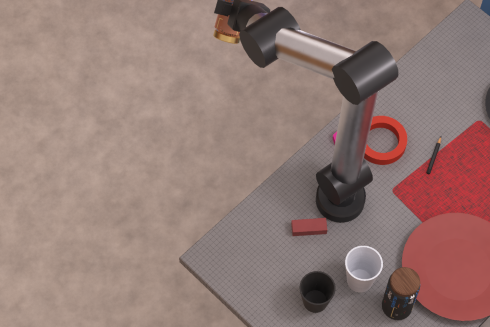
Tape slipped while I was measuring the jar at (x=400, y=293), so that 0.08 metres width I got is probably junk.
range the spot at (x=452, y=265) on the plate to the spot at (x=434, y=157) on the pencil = 0.26 metres
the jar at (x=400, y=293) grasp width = 0.06 metres
